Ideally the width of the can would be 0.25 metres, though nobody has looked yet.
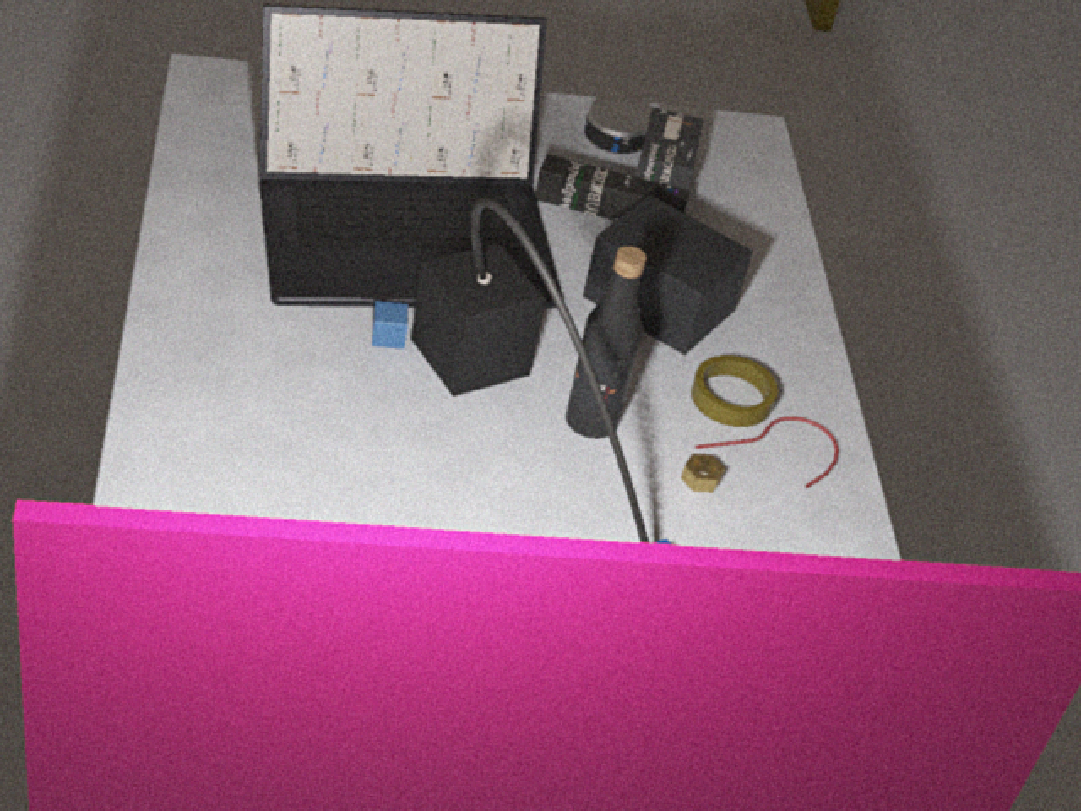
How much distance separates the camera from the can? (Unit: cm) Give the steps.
Real size: about 7.7 cm
Opposite edges: (586, 119), (643, 133)
Apparent size = sqrt((643 - 586)^2 + (133 - 119)^2) = 59 px
Focal length: about 1830 px
Depth = focal length * real size / apparent size = 1830 * 7.7 / 59 = 238.8 cm
